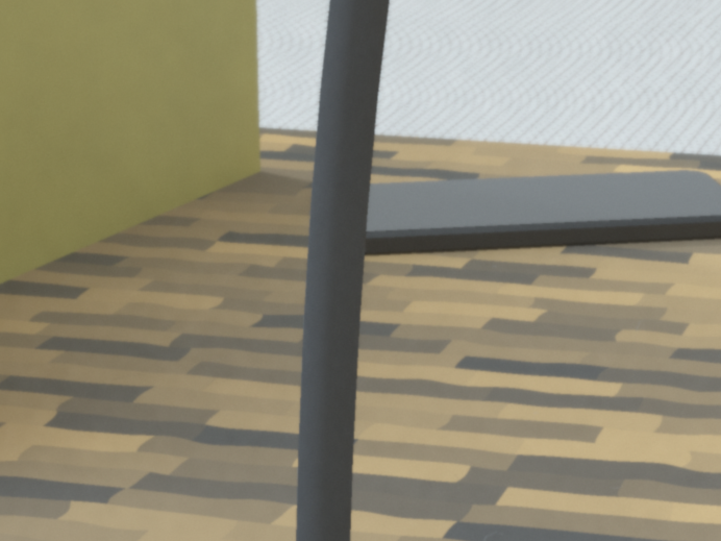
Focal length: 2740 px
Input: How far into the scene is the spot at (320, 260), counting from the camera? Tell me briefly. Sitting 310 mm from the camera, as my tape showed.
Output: Depth: 310 mm.
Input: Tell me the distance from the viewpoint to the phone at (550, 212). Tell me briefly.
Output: The camera is 708 mm from the phone at (550, 212).
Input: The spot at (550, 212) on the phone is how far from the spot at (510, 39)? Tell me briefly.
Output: 2888 mm
